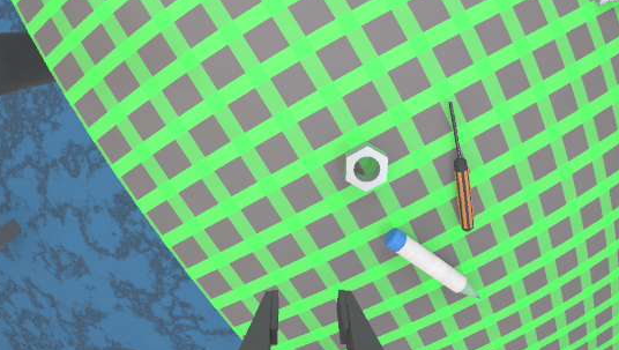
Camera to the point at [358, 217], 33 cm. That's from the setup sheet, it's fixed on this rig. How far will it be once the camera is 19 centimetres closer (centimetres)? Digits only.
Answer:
14
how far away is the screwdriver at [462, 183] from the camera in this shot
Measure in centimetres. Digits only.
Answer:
30.5
